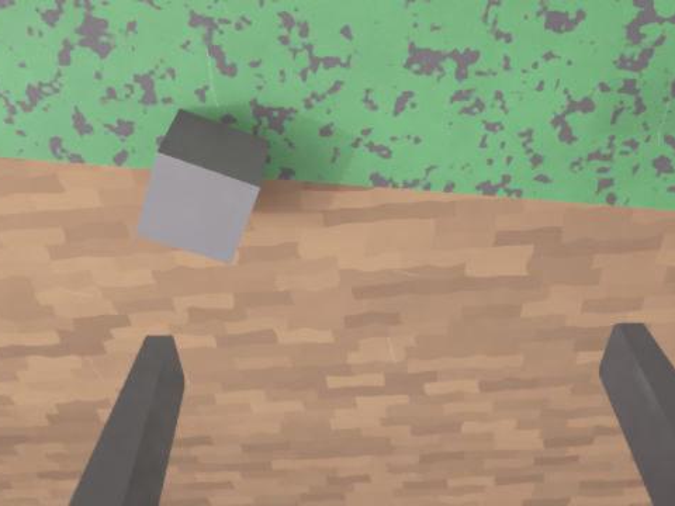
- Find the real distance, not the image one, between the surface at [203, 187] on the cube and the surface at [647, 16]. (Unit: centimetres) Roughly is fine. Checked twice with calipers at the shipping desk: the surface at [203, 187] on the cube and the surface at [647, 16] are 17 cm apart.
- 17 cm
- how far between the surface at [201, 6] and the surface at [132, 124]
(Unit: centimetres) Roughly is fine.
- 6 cm
